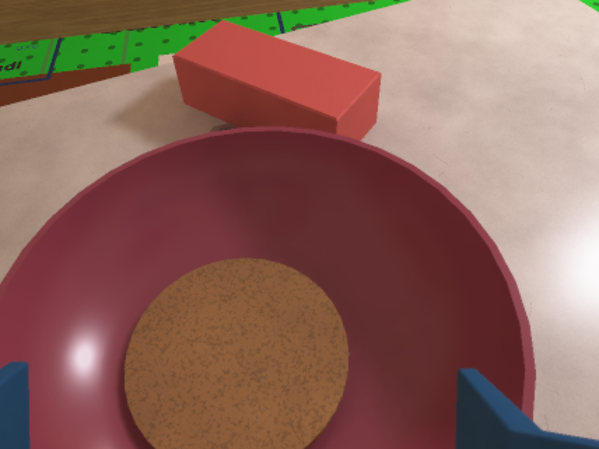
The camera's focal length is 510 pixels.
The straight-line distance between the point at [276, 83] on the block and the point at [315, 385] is 15.2 cm.
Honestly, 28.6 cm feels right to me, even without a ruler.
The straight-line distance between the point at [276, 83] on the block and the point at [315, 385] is 15.2 cm.
